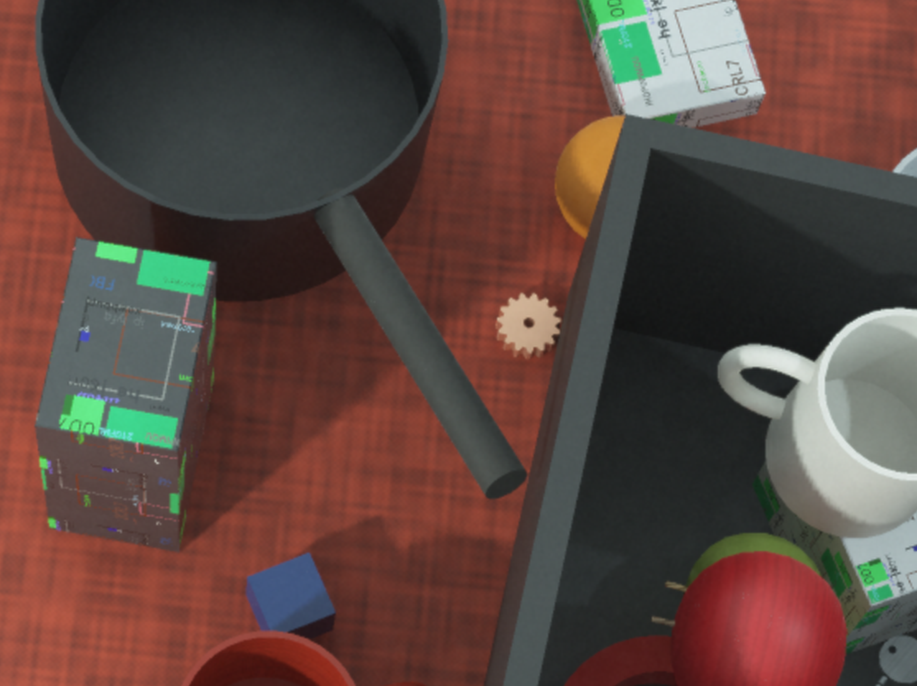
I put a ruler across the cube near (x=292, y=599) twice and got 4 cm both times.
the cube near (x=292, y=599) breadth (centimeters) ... 4
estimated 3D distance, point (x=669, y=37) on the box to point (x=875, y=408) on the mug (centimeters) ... 28
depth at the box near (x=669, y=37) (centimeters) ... 174
